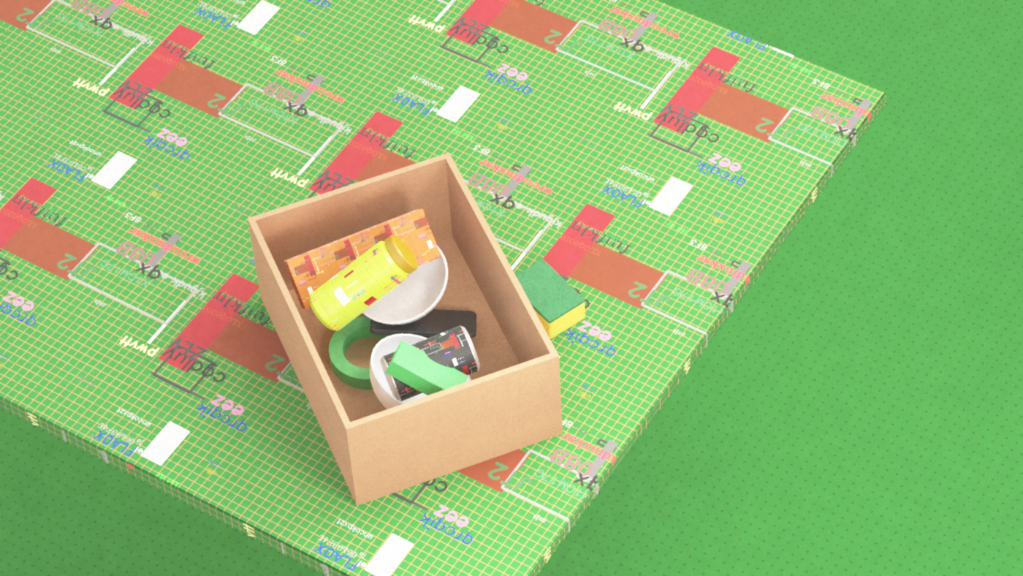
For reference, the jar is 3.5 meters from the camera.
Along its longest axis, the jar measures 0.14 meters.
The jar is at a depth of 3.5 meters.
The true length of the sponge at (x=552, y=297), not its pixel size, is 0.1 meters.
